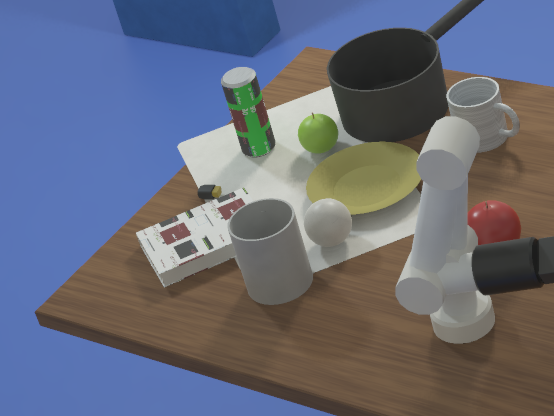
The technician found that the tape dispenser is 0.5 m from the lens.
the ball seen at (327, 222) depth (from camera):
2.5 m
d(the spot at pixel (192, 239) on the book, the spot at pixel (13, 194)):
1.5 m
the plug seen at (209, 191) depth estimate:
2.7 m
